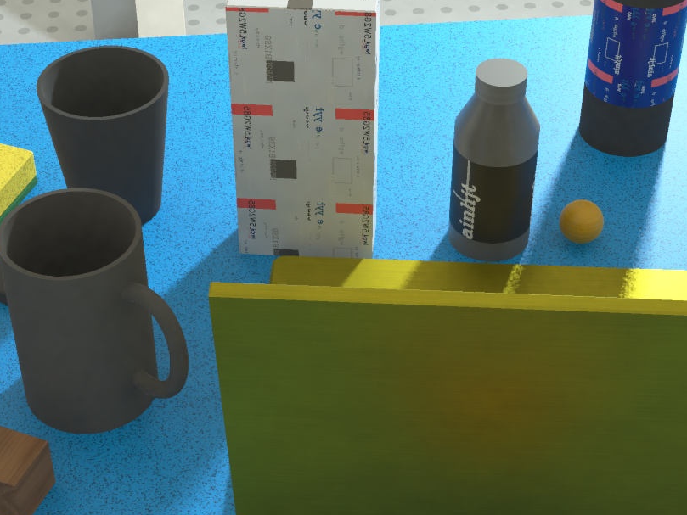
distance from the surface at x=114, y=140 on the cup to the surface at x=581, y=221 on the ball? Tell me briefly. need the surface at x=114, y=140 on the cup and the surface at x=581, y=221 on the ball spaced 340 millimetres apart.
Roughly 291 millimetres.
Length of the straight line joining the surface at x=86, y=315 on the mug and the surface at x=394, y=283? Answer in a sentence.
I'd say 212 millimetres.
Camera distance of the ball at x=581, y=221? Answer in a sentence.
I'd say 957 millimetres.
